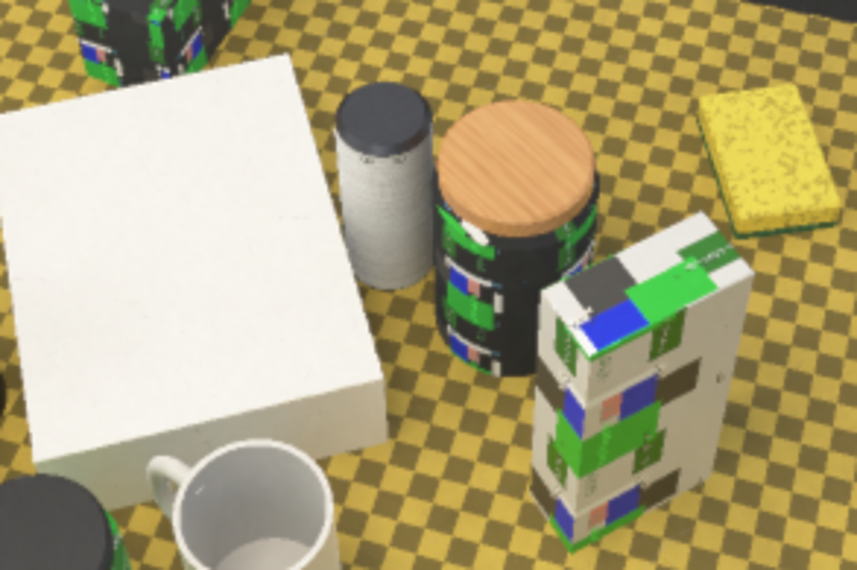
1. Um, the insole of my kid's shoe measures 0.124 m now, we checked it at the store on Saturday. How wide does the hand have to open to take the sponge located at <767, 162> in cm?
6.6 cm
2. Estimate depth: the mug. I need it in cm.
91.8 cm
